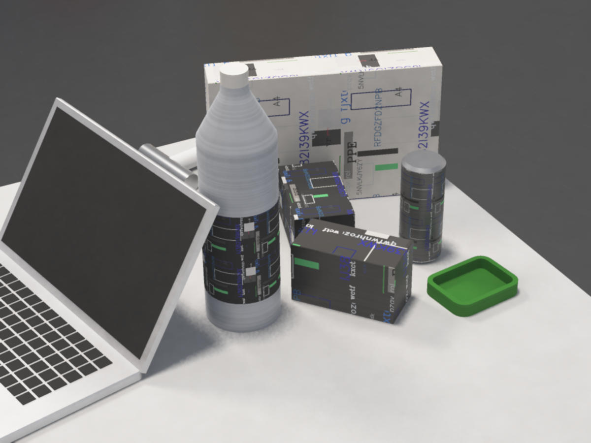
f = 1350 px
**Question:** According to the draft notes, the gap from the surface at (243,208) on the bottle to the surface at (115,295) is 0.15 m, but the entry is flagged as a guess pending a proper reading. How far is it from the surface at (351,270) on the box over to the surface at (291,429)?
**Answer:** 0.22 m

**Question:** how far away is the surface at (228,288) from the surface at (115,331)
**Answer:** 0.13 m

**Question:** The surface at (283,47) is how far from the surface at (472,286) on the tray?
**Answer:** 2.28 m

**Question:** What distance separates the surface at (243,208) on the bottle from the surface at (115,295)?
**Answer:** 0.18 m

